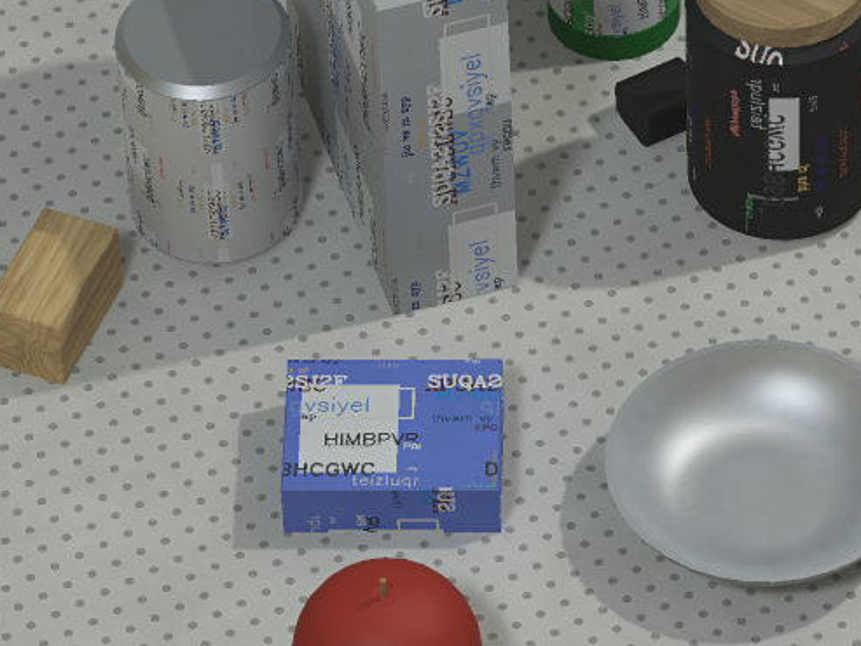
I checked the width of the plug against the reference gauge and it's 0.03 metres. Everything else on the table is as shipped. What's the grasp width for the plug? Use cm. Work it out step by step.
Actual size = 3.0 cm, as given
No estimate is needed, so the answer is 3.0 cm.
